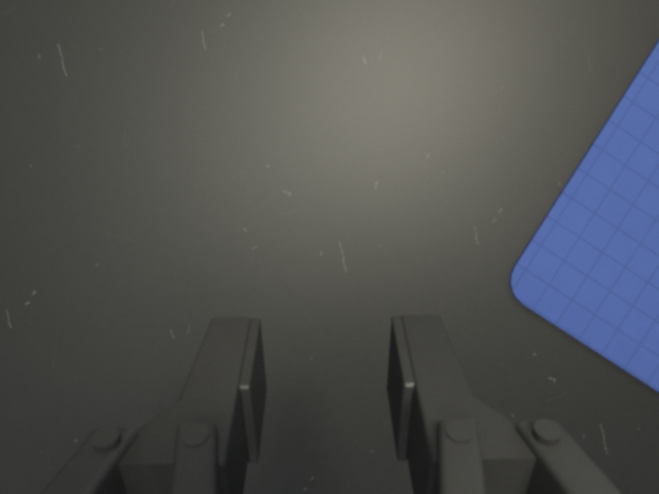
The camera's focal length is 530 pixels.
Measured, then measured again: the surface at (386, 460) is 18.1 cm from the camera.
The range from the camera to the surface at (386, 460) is 18.1 cm.
